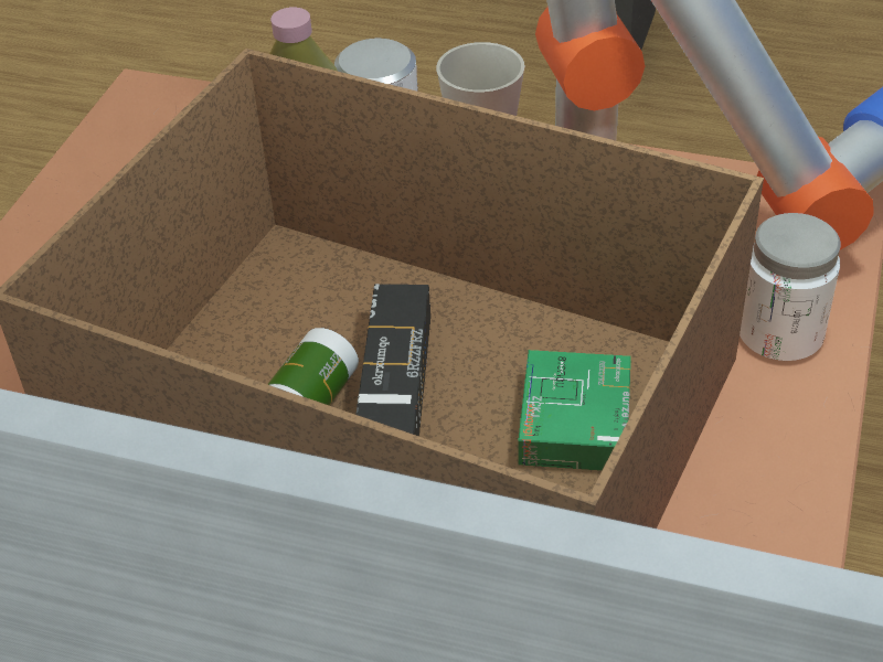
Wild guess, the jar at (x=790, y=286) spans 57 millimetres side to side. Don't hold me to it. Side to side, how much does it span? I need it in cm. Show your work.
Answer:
Depth ~ 99.5 cm
Edges: (749, 280), (834, 293)
Span in pixels = sqrt((834 - 749)**2 + (293 - 280)**2) = 86 px
Focal length ~ 1400 px
True span = depth * span in pixels / focal length = 99.5 * 86 / 1400 = 6.1 cm
